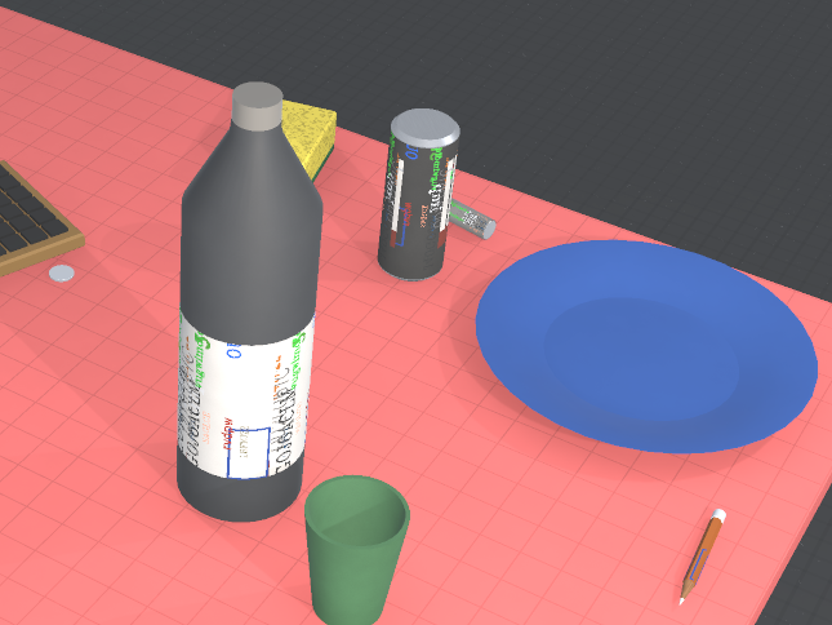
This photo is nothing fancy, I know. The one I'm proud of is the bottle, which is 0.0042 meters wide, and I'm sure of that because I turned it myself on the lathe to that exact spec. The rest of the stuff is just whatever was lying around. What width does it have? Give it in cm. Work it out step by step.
0.0042 meters can't be right, so I'll go by the picture.
Depth ≈ 115.5 cm
Opposite edges: (179, 298), (316, 305)
Size in pixels = √((316 − 179)² + (305 − 298)²) = 137 px
Focal length ≈ 1830 px
Actual size = depth × size in pixels / focal length = 115.5 × 137 / 1830 = 8.6 cm
